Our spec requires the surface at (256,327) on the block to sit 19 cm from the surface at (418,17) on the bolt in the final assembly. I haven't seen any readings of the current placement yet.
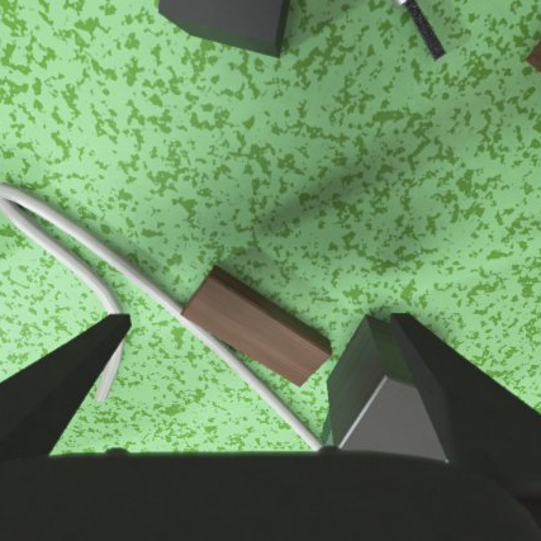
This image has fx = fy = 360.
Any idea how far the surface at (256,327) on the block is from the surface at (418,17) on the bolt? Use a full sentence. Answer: The segment joining the surface at (256,327) on the block and the surface at (418,17) on the bolt has a length of 13.8 cm.
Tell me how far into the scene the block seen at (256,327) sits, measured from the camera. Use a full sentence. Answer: The camera is separated from the block seen at (256,327) by 16.9 cm.
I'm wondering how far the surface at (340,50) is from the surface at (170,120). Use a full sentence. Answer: Measured in 3D, the distance from the surface at (170,120) to the surface at (340,50) is 7.2 cm.
